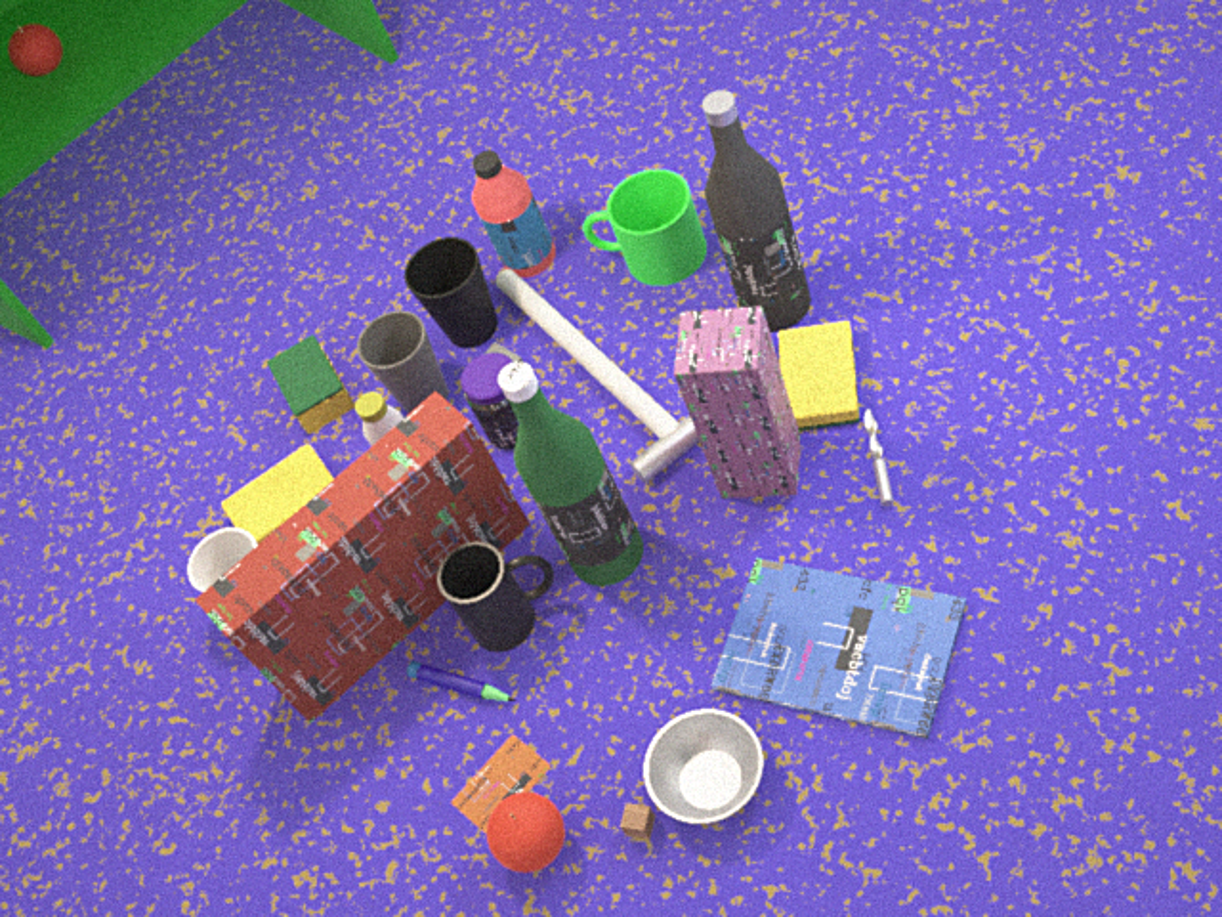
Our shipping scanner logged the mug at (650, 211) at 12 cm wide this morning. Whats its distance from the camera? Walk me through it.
True size: about 12.0 cm (given)
Opposite edges: (616, 190), (698, 267)
Size in the image = sqrt((698 - 616)^2 + (267 - 190)^2) = 112 px
Focal length: about 1650 px
Depth = focal length * true size / size in the image = 1650 * 12.0 / 112 = 176.8 cm
